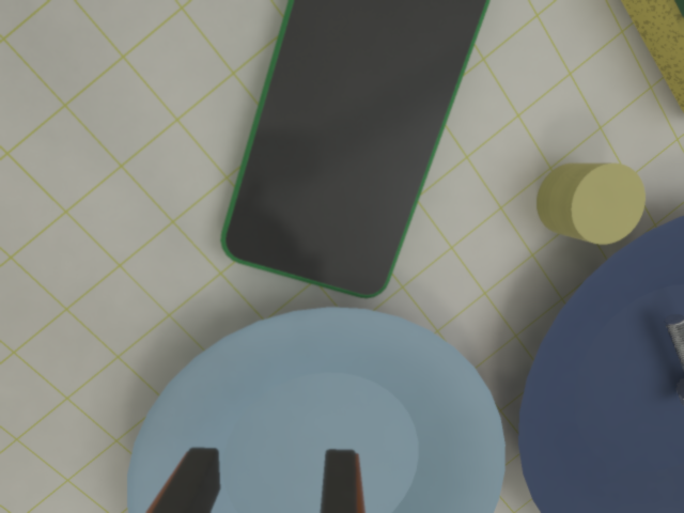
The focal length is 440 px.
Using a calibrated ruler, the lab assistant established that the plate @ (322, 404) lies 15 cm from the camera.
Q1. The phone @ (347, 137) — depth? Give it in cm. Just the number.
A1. 12.9

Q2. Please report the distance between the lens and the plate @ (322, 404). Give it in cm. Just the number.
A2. 15

